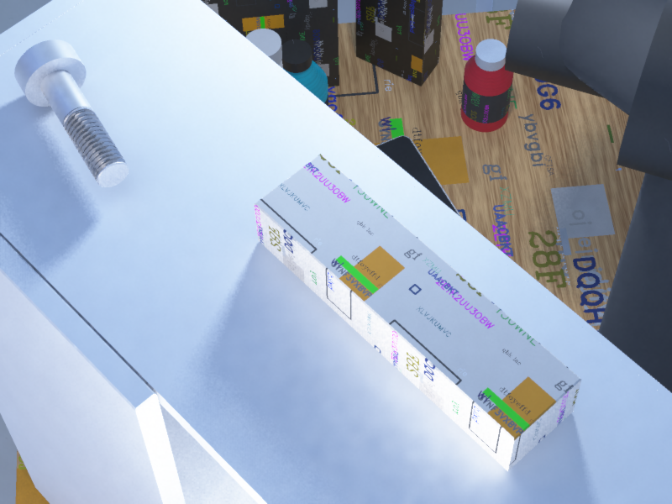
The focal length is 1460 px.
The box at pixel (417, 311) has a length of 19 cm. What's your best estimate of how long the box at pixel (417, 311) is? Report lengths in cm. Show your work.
Real size ≈ 19.0 cm (your figure)
Answer: 19.0 cm
